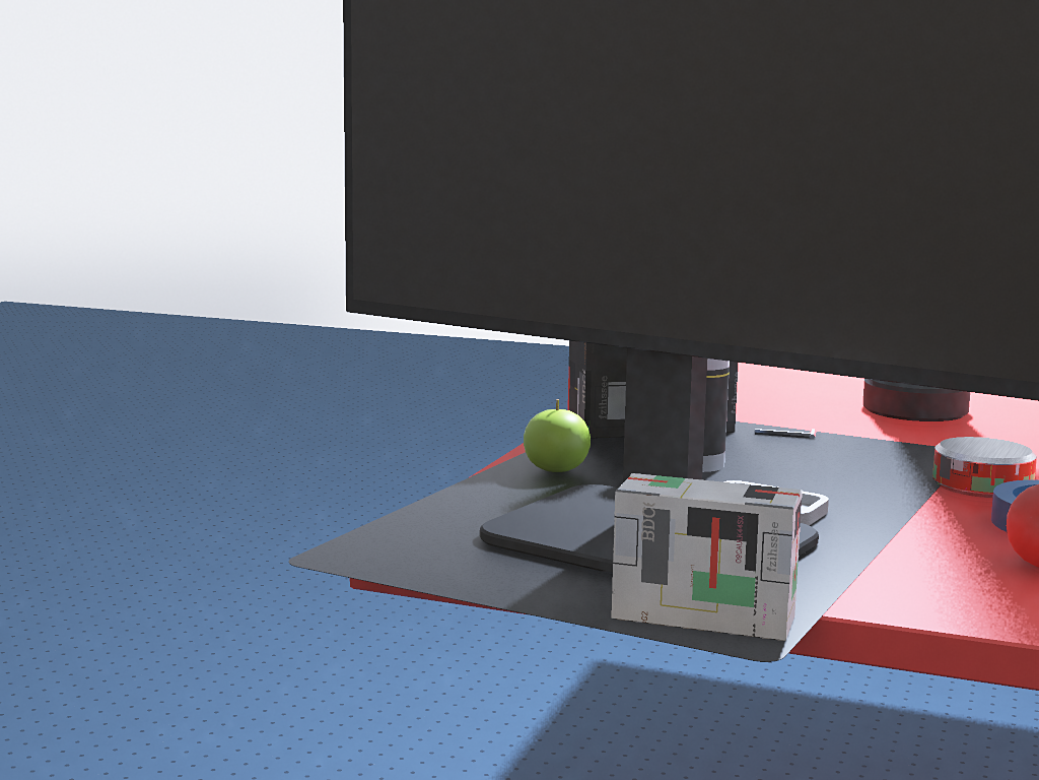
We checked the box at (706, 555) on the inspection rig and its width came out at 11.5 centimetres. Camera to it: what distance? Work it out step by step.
Physical size = 11.5 cm (from the question)
Edges: (614, 547), (796, 565)
Apparent size = sqrt((796 - 614)^2 + (565 - 547)^2) = 183 px
Focal length: about 1410 px
Depth = focal length * physical size / apparent size = 1410 * 11.5 / 183 = 88.6 cm
